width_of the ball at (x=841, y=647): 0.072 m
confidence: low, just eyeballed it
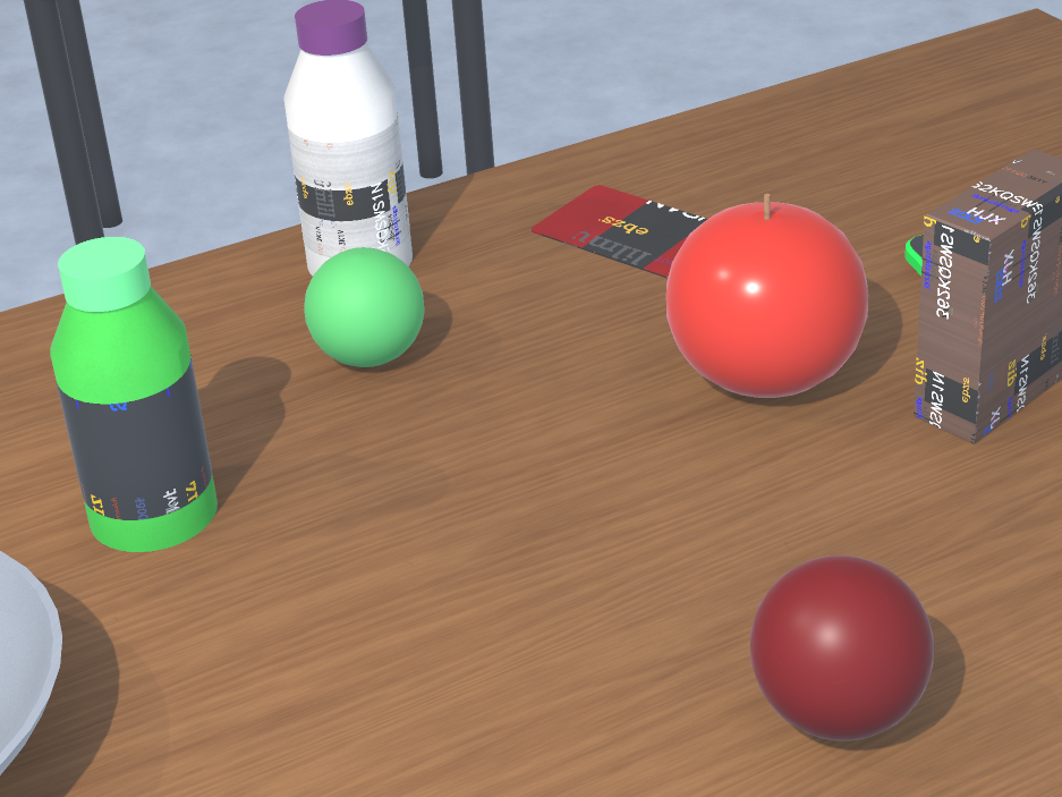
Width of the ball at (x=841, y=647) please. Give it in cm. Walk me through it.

Depth ~ 59.3 cm
Endpoints: (750, 648), (933, 648)
Apparent span = 933 - 750 = 183 px
Focal length ~ 1920 px
Real span = depth * apparent span / focal length = 59.3 * 183 / 1920 = 5.7 cm
